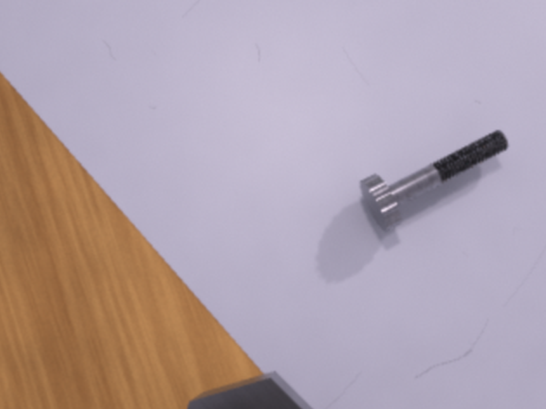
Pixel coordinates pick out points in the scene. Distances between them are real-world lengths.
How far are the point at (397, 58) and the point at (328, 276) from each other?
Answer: Around 0.063 meters.
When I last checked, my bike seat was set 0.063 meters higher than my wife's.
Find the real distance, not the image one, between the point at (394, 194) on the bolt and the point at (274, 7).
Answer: Around 0.064 meters, point to point.
